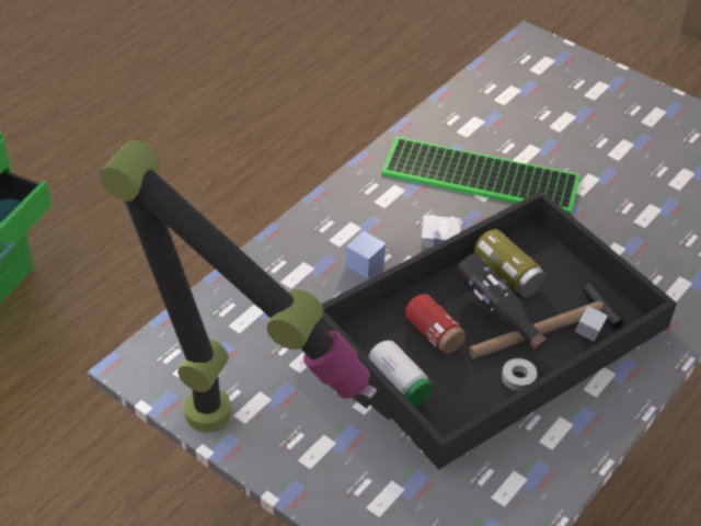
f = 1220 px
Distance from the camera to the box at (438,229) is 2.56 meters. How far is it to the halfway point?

It works out to 1.28 meters.

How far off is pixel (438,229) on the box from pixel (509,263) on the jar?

I get 0.19 meters.

